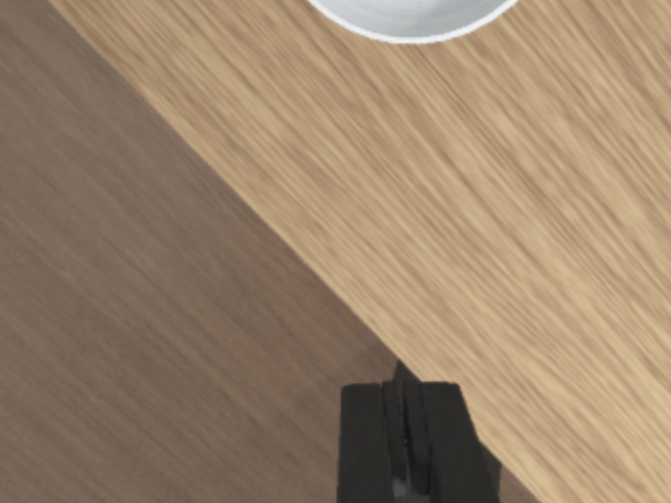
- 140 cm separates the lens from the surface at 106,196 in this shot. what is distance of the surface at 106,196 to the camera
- 140 cm.
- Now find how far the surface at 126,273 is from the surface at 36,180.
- Approximately 27.6 cm.
